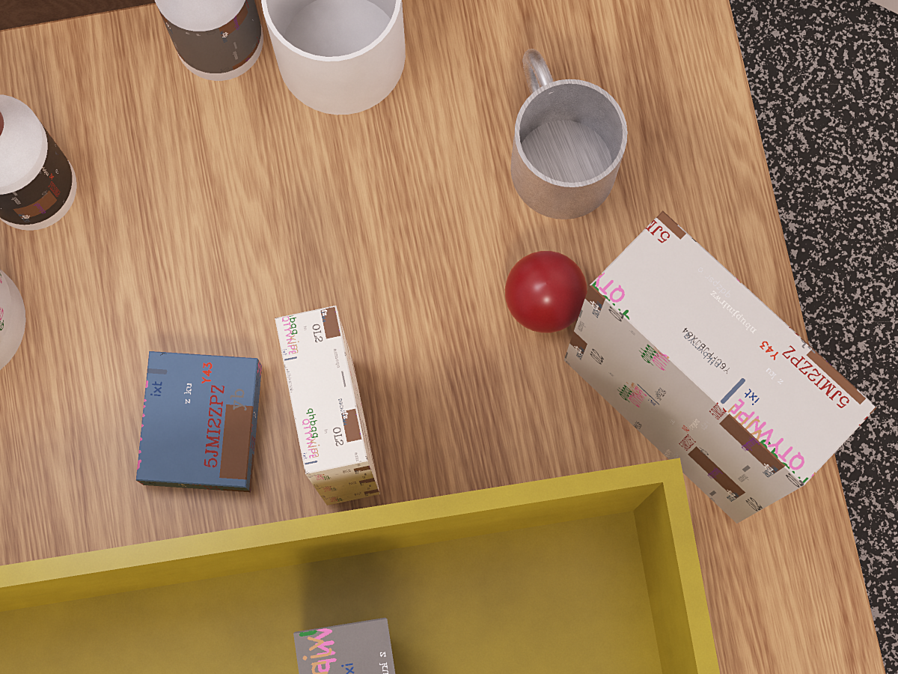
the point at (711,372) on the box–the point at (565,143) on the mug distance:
0.307 metres
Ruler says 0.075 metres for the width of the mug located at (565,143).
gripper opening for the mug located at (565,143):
0.075 metres
